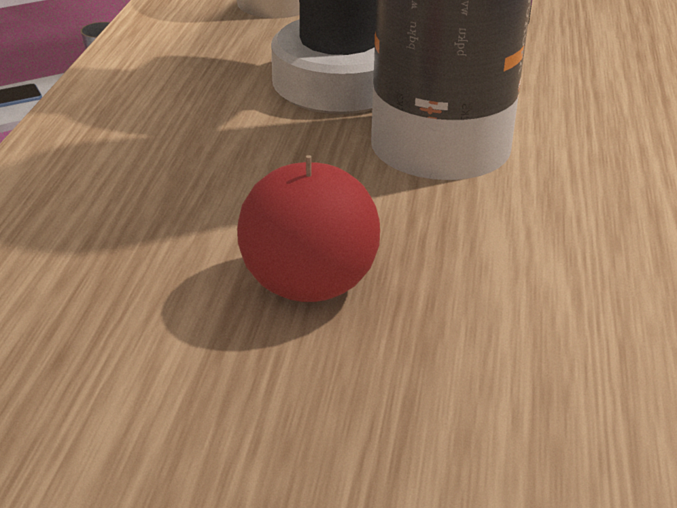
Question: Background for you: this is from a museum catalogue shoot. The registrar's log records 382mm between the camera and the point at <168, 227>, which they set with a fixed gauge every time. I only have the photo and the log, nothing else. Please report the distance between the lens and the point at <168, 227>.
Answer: 382mm.

